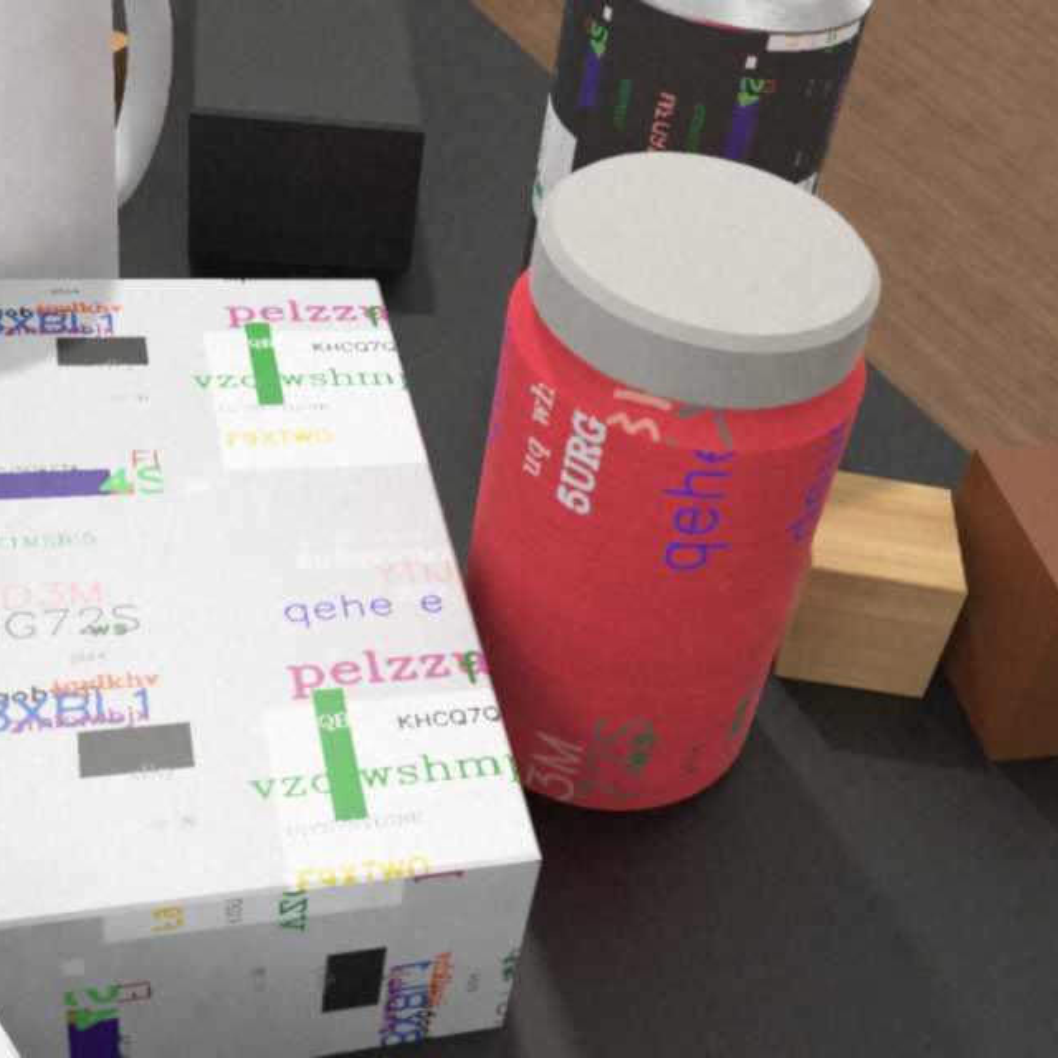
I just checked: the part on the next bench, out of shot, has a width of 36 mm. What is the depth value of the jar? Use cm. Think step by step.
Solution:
Real size ≈ 6.0 cm
Edges: (485, 455), (822, 510)
Size in pixels = √((822 - 485)² + (510 - 455)²) = 341 px
Focal length ≈ 1650 px
Depth = focal length · real size / size in pixels = 1650 · 6.0 / 341 = 29.0 cm
